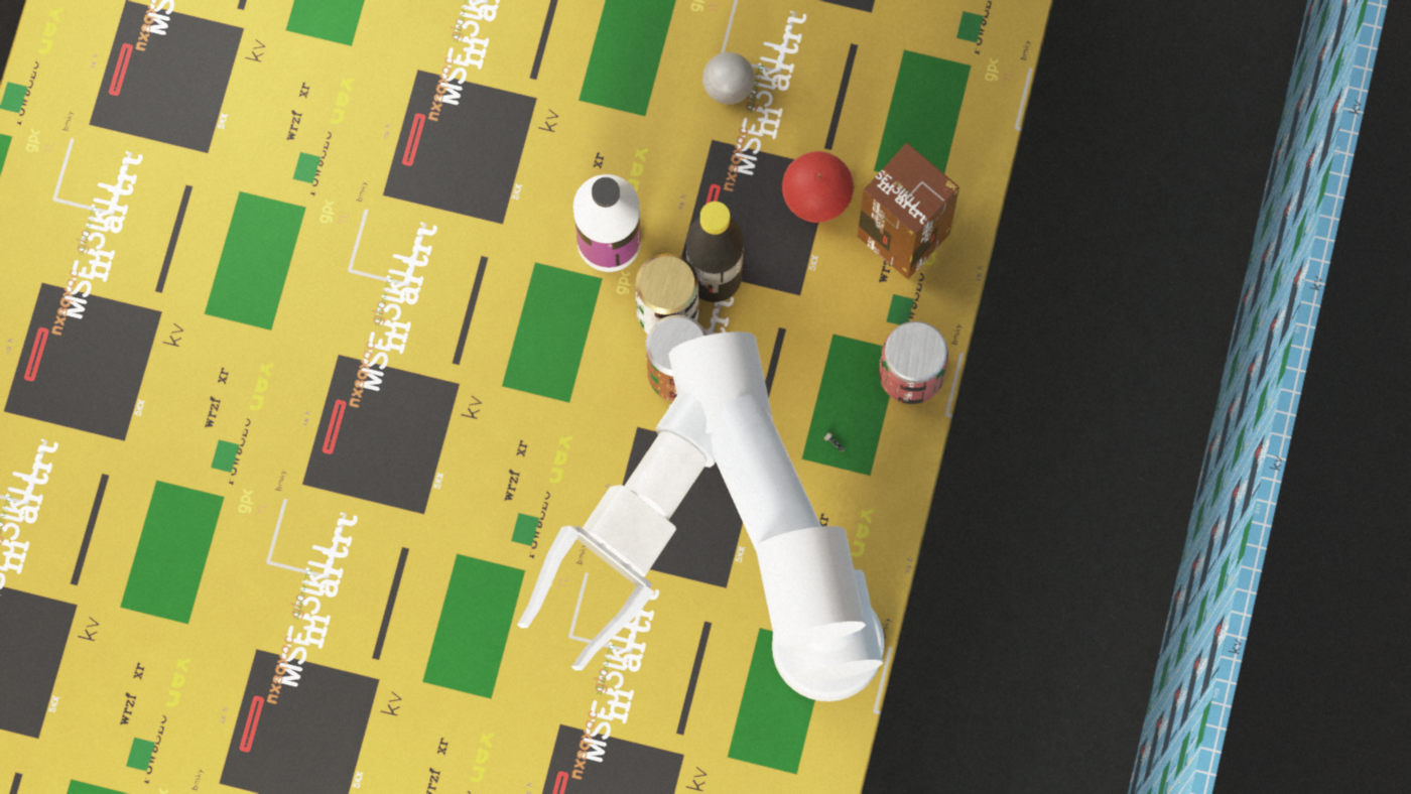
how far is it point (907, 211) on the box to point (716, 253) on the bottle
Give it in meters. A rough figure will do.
Approx. 0.2 m

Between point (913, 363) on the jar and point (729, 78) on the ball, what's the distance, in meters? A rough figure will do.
Approx. 0.4 m

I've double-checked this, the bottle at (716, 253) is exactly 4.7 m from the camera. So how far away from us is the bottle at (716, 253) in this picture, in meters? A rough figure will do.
4.7 m

